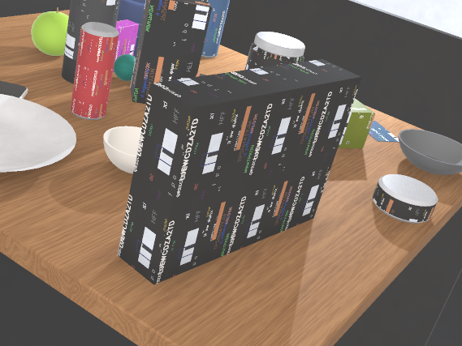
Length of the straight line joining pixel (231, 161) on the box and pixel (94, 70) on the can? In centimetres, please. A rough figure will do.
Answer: 37cm
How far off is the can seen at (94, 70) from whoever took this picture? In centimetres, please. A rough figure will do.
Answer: 100cm
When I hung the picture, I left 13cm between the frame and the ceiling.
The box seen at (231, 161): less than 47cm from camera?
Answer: no
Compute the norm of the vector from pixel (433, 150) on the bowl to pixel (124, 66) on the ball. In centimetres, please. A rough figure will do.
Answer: 54cm
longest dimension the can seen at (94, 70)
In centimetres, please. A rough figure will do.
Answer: 14cm
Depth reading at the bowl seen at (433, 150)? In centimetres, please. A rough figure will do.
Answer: 120cm
